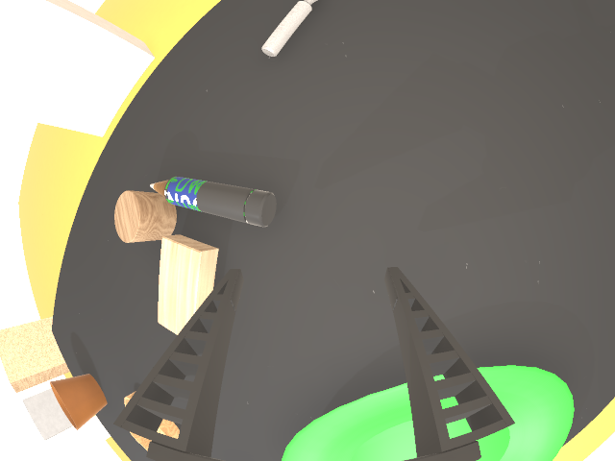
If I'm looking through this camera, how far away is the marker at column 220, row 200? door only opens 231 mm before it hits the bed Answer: 126 mm
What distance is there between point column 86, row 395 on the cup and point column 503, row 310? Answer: 499 mm
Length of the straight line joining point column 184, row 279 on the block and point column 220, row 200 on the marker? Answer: 56 mm
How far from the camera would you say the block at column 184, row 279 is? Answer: 137 mm
